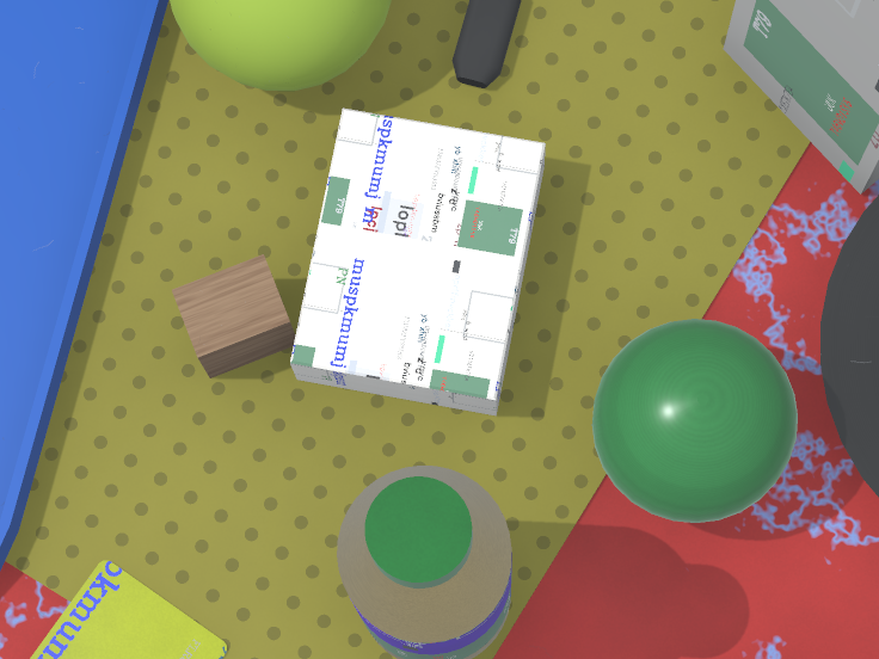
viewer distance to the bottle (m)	0.623
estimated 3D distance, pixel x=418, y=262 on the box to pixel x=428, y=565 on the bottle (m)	0.164
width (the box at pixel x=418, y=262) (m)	0.07
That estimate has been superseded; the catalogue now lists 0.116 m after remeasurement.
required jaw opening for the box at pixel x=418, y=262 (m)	0.116
